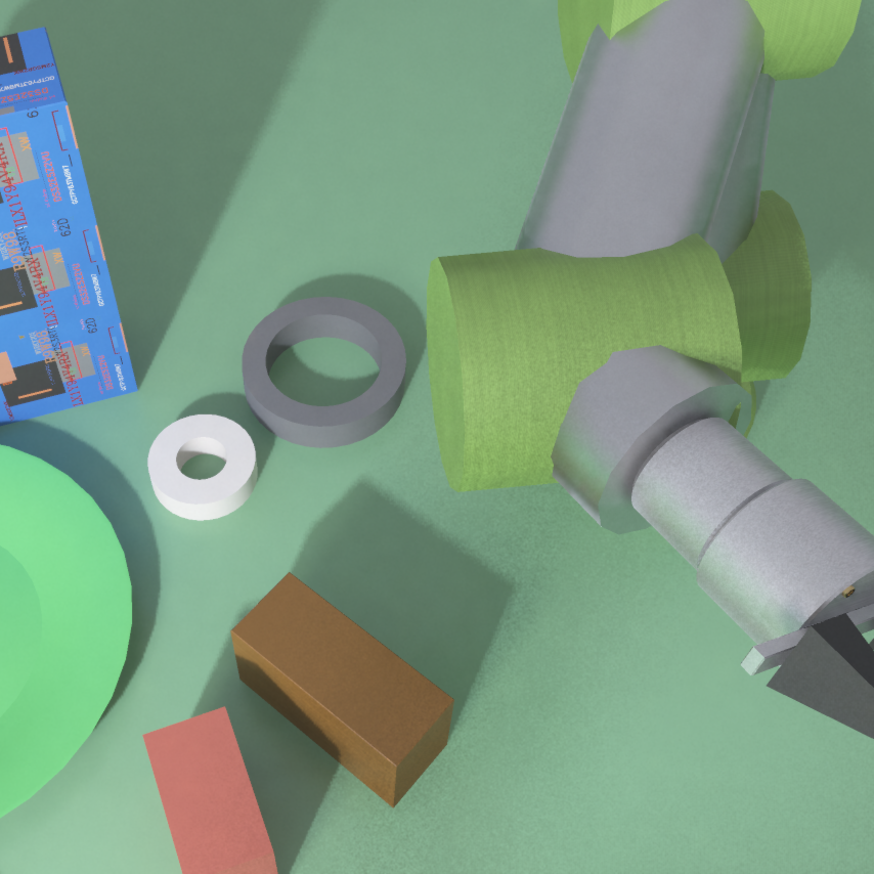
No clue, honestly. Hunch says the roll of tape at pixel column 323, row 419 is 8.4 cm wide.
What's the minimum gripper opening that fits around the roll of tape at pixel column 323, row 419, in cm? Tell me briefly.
10.5 cm or so.
